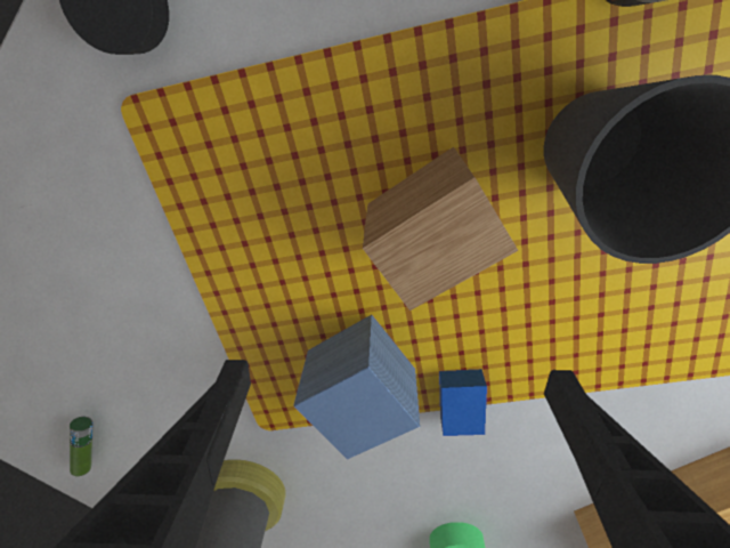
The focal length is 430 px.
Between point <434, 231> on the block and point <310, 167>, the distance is 10.8 centimetres.
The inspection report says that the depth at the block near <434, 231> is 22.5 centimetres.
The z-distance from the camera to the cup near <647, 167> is 26 centimetres.
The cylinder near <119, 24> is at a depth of 23.8 centimetres.
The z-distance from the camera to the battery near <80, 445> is 40.3 centimetres.
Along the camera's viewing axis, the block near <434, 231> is 22.5 centimetres out.
